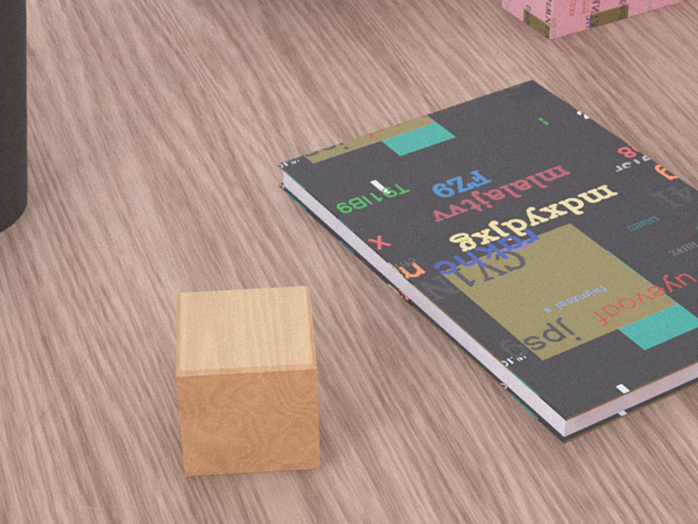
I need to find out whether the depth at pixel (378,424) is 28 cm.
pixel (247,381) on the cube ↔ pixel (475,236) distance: 15 cm.
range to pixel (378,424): 58 cm.
